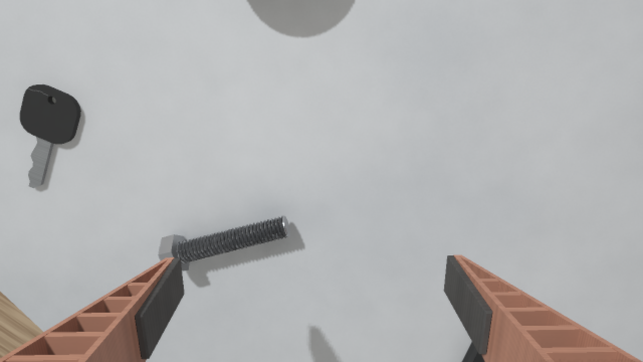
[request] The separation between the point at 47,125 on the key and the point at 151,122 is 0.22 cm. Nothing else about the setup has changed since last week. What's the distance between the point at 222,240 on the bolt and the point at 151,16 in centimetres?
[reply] 11.3 cm
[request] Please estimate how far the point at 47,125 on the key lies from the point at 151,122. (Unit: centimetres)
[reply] That 0.22 cm doesn't fit this picture. I'd estimate 5 cm.
